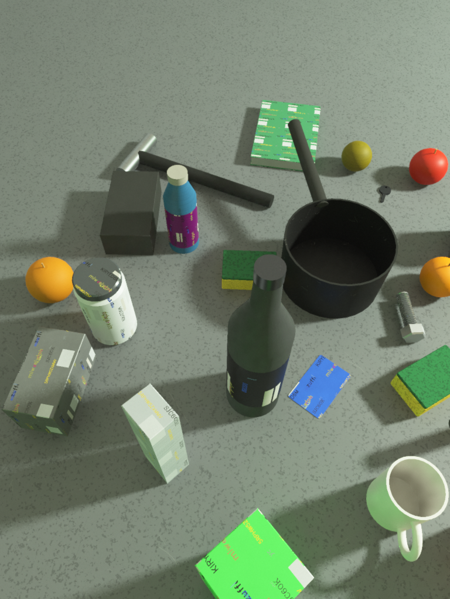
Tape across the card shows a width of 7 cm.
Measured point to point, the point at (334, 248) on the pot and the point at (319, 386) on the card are 34 cm apart.
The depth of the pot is 112 cm.
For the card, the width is 7 cm.
